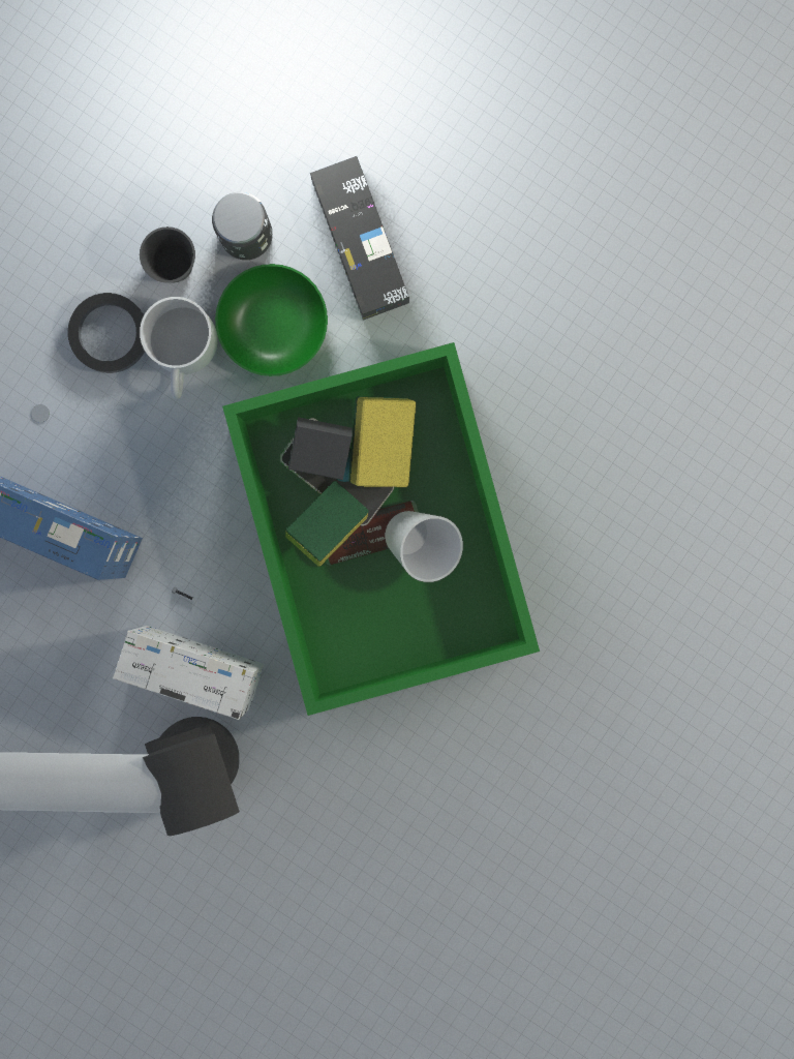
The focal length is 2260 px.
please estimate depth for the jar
Approximately 9.3 ft.

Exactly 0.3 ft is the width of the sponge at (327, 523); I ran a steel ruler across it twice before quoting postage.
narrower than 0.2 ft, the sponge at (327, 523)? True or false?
false

